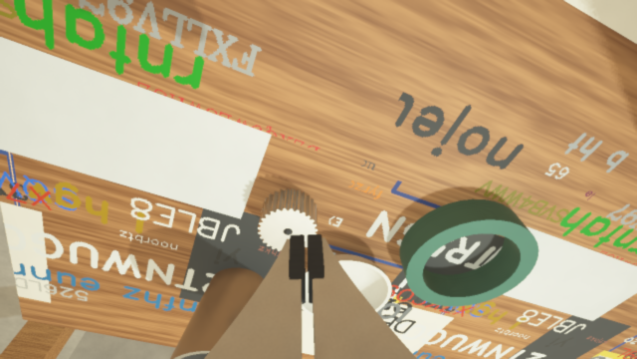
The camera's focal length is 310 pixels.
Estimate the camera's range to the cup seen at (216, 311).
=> Around 23.7 centimeters.
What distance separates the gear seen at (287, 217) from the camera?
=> Its depth is about 21.6 centimeters.
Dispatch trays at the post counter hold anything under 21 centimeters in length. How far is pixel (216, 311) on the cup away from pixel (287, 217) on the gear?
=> The distance is about 9.5 centimeters.
